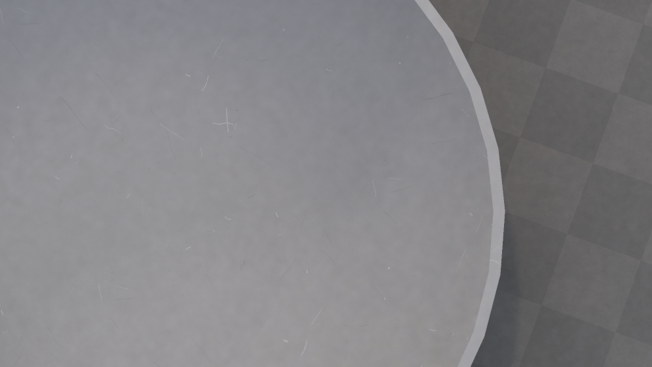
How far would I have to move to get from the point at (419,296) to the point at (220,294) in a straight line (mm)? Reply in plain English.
In the real scene, the point at (419,296) and the point at (220,294) are separated by 56 mm, point to point.

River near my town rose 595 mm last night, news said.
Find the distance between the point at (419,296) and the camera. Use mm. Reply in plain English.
The point at (419,296) sits 799 mm from the camera.

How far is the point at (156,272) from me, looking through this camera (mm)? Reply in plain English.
Along the camera's viewing axis, the point at (156,272) is 819 mm out.

